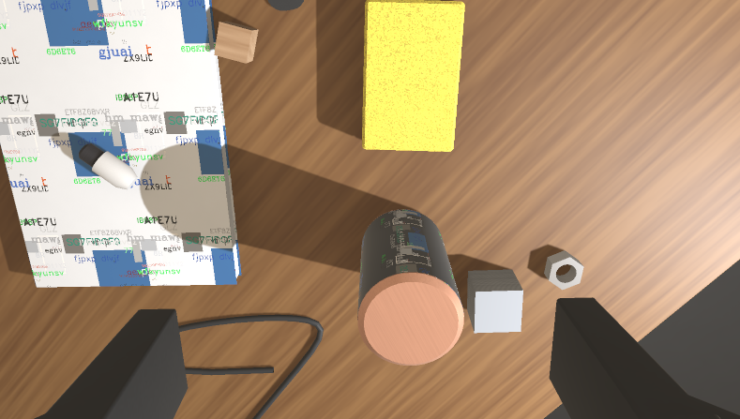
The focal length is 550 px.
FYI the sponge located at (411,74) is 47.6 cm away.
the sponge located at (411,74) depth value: 47.6 cm
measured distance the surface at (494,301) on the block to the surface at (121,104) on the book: 39.1 cm
